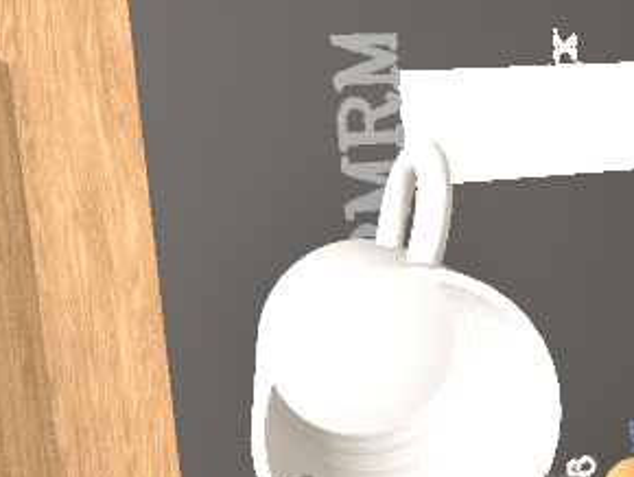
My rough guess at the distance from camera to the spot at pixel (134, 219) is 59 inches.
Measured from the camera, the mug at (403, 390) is 11.2 inches away.
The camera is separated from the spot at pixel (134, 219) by 42.4 inches.
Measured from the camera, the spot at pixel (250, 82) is 10.9 inches away.
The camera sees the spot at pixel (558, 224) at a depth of 11.4 inches.
